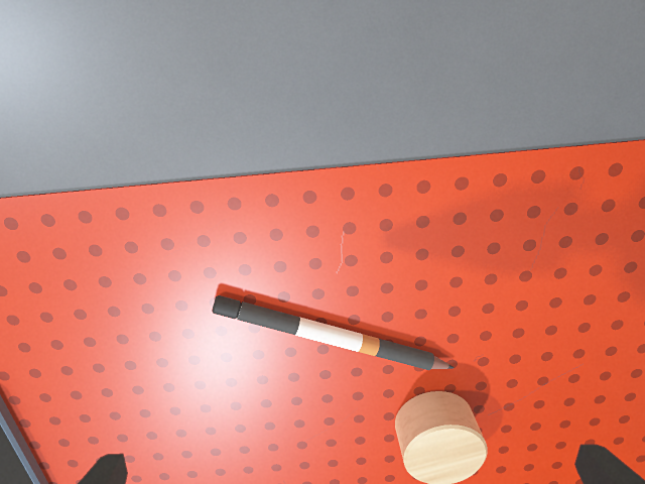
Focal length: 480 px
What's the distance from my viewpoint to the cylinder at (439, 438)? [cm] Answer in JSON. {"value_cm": 23.2}
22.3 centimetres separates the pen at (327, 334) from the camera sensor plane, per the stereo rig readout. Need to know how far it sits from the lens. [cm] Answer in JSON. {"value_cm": 22.3}
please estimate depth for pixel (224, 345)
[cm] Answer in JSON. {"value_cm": 23.2}
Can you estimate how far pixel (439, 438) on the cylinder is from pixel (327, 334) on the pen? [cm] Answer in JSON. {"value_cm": 7.4}
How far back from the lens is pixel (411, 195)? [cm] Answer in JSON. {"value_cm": 20.4}
